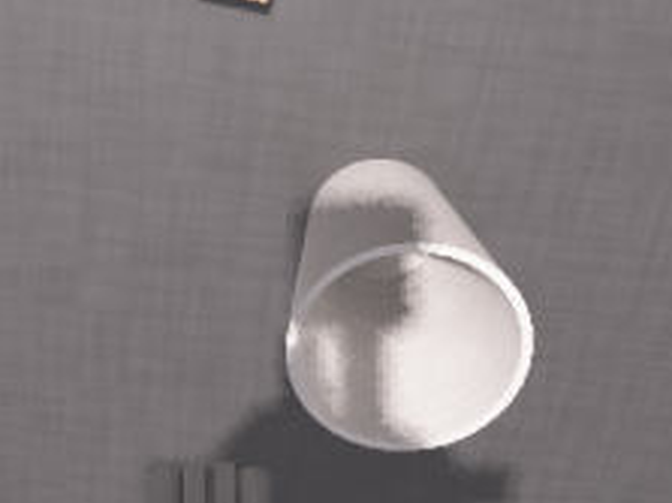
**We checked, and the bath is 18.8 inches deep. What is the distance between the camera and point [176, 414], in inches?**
17.8 inches

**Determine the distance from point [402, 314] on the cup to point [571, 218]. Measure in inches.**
3 inches

